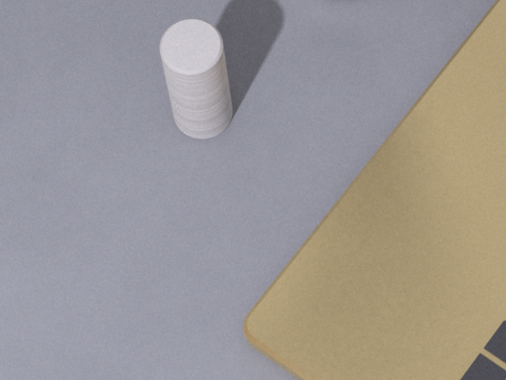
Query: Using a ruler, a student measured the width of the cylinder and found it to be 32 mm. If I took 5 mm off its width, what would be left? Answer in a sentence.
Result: That would be 27 mm.
